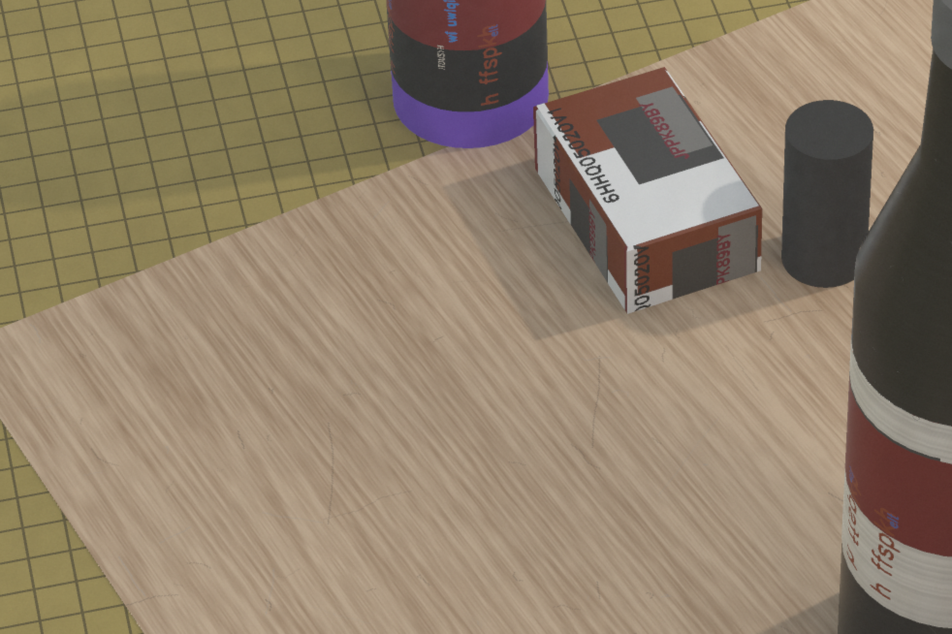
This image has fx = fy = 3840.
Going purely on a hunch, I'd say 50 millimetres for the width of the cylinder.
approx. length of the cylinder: 57 millimetres
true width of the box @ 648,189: 49 millimetres
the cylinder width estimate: 25 millimetres
